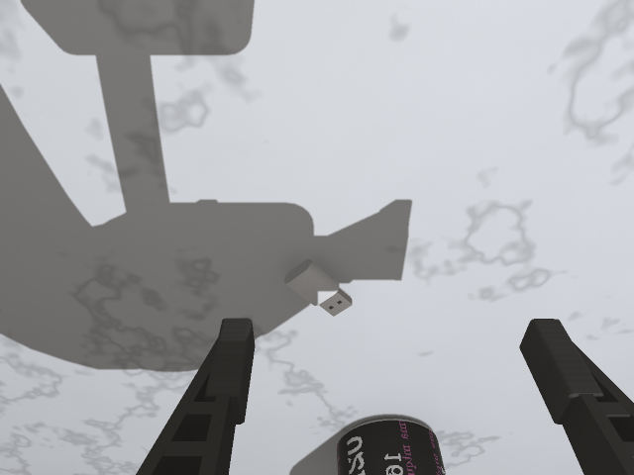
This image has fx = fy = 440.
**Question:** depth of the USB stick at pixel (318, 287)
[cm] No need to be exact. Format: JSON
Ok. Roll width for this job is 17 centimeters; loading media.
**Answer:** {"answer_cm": 20}

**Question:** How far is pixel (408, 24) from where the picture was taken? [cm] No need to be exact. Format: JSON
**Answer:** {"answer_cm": 14}

